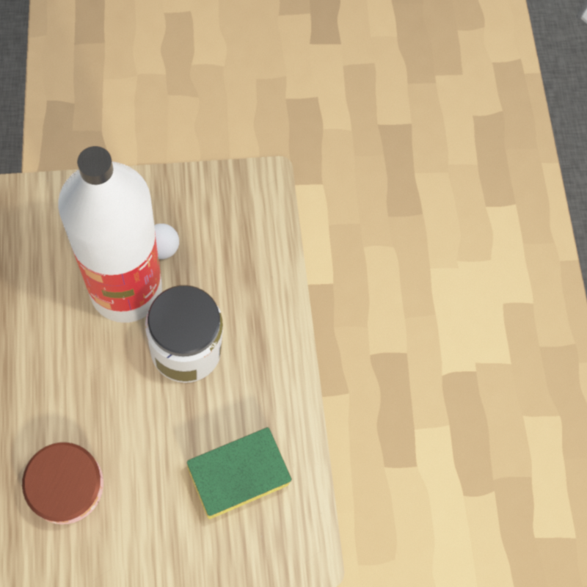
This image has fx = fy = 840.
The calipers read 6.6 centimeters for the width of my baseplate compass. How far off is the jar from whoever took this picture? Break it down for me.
Physical size ≈ 7.8 cm
Edges: (147, 333), (221, 333)
Apparent size = 221 - 147 = 74 px
Depth = focal length × physical size / apparent size = 840 × 7.8 / 74 = 88.5 cm
